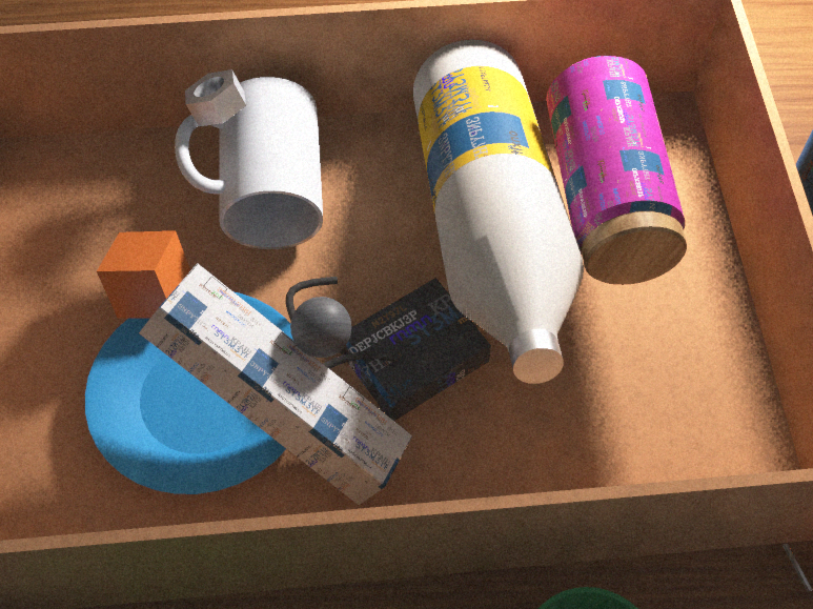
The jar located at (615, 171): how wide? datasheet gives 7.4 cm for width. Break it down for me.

True span = 7.4 cm (from the question)
Answer: 7.4 cm
